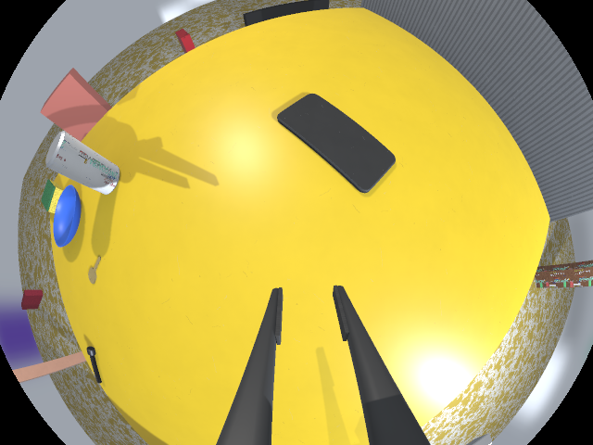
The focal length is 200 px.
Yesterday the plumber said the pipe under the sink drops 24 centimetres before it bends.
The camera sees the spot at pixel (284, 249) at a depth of 21 centimetres.
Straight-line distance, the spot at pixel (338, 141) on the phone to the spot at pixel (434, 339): 29 centimetres.
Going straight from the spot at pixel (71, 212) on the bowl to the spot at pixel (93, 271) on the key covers 16 centimetres.
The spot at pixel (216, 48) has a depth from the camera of 29 centimetres.
